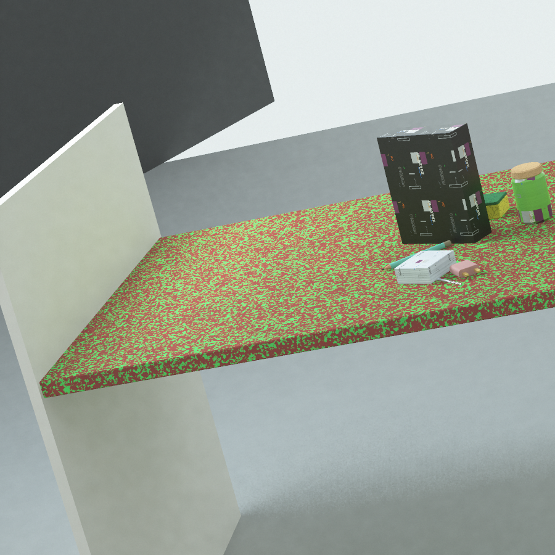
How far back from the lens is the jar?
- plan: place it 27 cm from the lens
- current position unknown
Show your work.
True size ≈ 6.0 cm
Edge pixels: (515, 197), (547, 189)
Size in the image = sqrt((547 - 515)^2 + (197 - 189)^2) = 33 px
Focal length ≈ 1700 px
Depth = focal length * true size / size in the image = 1700 * 6.0 / 33 = 309.1 cm
